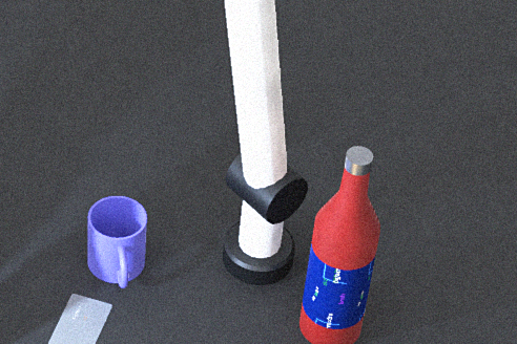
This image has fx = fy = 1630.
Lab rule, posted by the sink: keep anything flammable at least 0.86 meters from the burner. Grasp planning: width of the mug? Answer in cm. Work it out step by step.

Distance ≈ 202.8 cm
Edges: (87, 240), (145, 243)
Span in the image = √((145 − 87)² + (243 − 240)²) = 58 px
Physical span = distance × span in the image ÷ focal length = 202.8 × 58 ÷ 1630 = 7.2 cm
